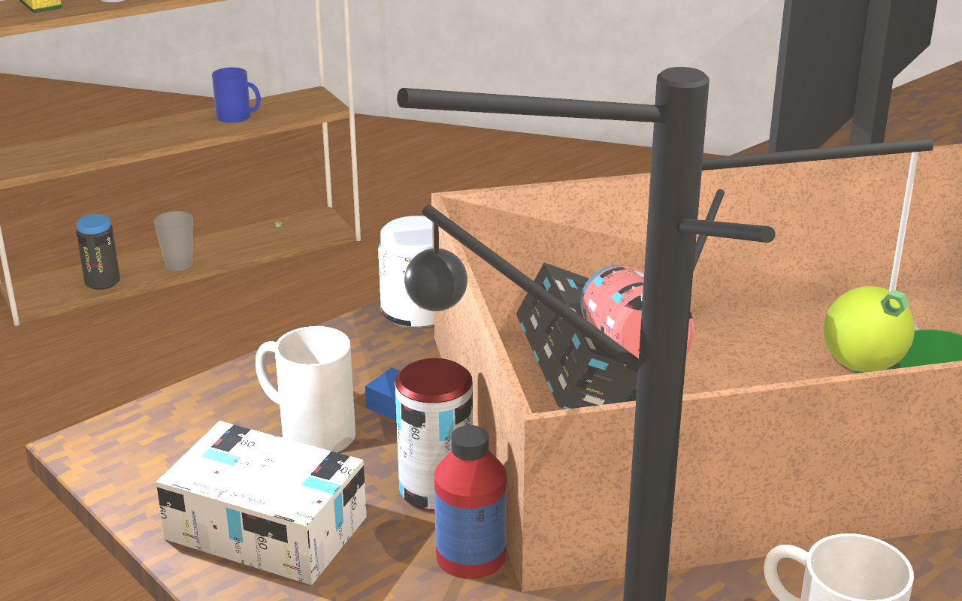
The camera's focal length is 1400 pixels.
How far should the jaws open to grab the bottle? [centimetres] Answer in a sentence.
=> In reality, the bottle is 5.7 cm wide.
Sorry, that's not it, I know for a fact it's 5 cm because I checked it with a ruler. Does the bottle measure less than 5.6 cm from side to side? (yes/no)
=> Yes
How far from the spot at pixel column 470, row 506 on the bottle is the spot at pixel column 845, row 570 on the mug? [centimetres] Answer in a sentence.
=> Between the spot at pixel column 845, row 570 on the mug and the spot at pixel column 470, row 506 on the bottle, the distance is 25.7 cm.
